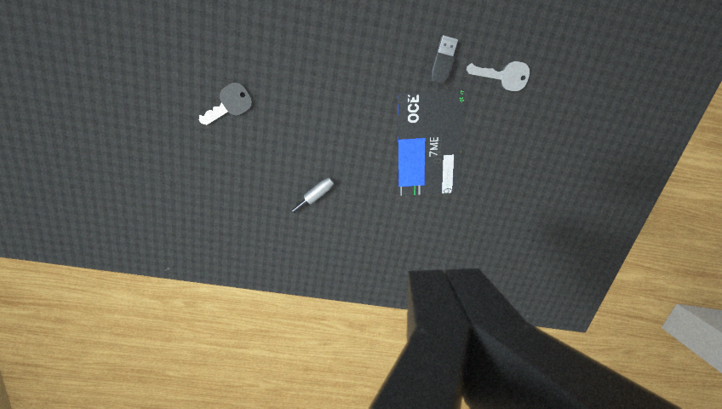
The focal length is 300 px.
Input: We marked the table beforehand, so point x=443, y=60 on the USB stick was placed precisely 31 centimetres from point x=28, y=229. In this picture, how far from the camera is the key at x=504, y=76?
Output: approx. 19 centimetres
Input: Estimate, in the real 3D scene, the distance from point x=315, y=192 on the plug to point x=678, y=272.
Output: approx. 133.7 centimetres
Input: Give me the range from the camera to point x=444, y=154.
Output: approx. 20.8 centimetres
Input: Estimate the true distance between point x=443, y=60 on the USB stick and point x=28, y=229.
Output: 31 centimetres
